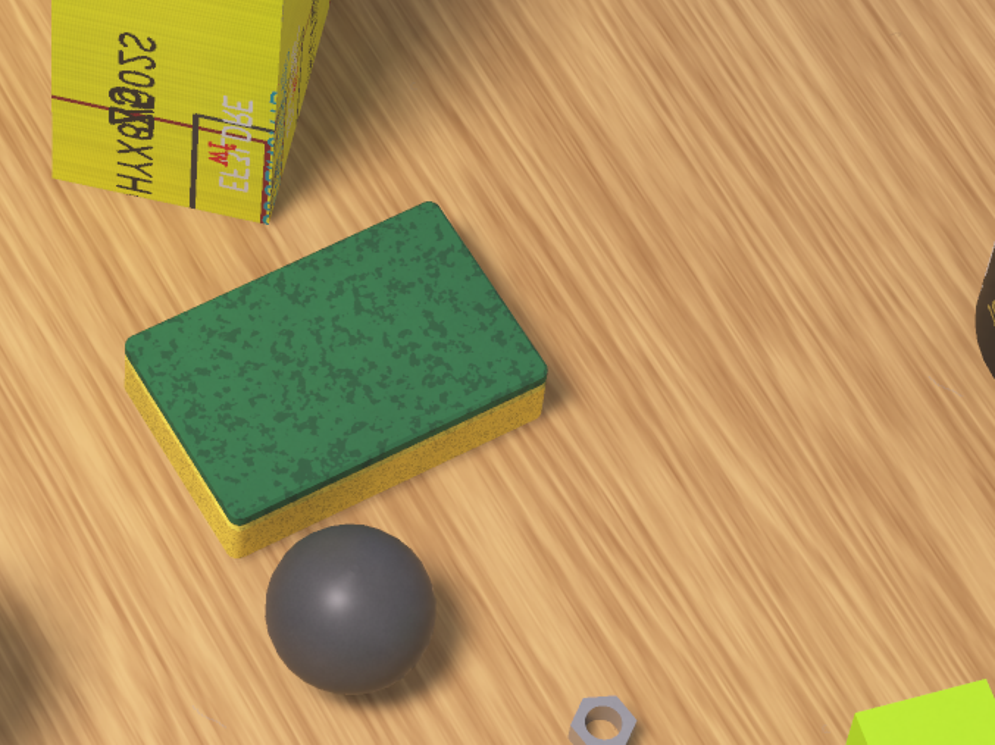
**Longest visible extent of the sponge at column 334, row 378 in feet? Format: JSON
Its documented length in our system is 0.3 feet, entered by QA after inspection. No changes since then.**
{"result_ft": 0.3}

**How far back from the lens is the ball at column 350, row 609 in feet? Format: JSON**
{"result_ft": 3.9}

